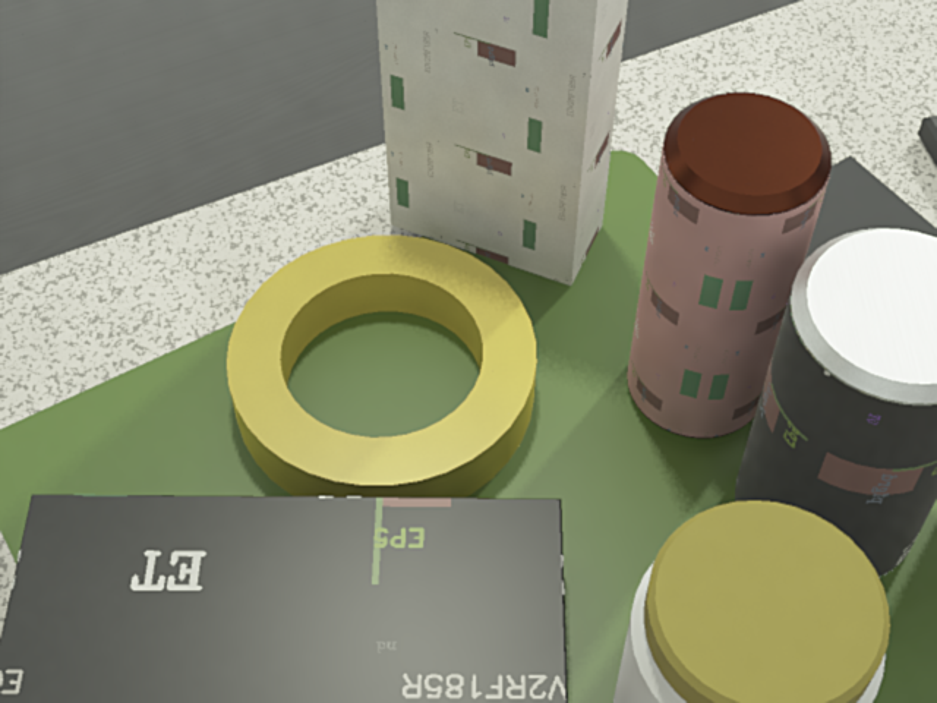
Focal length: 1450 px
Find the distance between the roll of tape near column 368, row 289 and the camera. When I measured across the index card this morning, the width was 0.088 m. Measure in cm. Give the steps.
Physical size ≈ 11.4 cm
Edges: (227, 366), (535, 366)
Size in pixels = 535 − 227 = 308 px
Distance from the camera = focal length × physical size ÷ size in pixels = 1450 × 11.4 ÷ 308 = 53.7 cm
